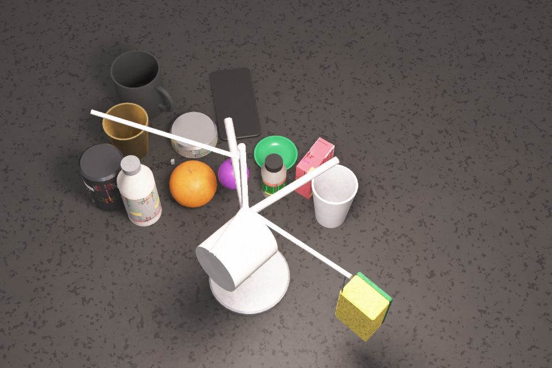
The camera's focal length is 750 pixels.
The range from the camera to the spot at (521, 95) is 143.7 centimeters.
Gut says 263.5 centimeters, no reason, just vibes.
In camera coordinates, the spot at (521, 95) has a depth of 143.7 centimeters.
